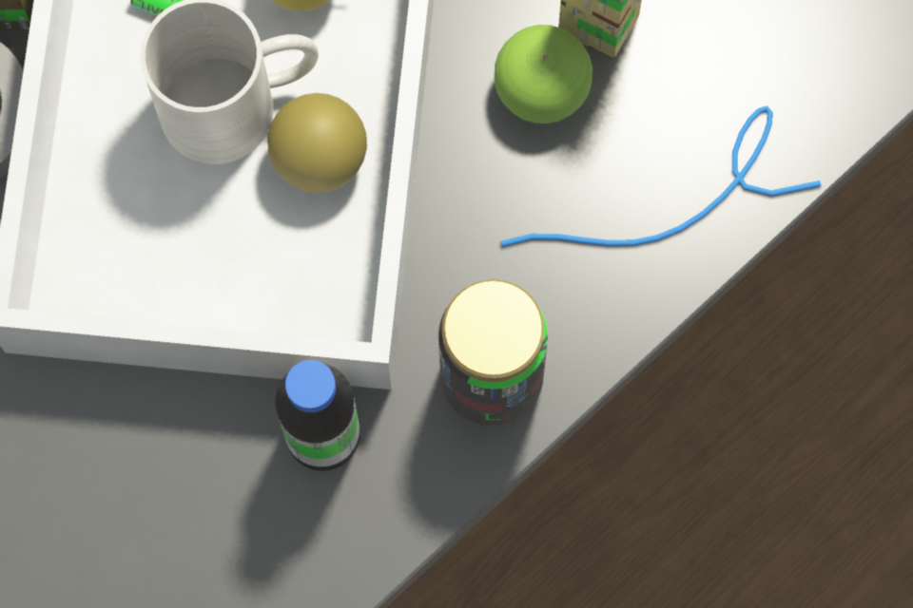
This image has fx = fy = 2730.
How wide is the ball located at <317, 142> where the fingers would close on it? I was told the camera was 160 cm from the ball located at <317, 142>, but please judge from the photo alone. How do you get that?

Distance ≈ 180.6 cm
Endpoints: (282, 177), (352, 107)
Span in the image = √((352 - 282)² + (177 - 107)²) = 99 px
Actual span = distance × span in the image / focal length = 180.6 × 99 / 2730 = 6.5 cm
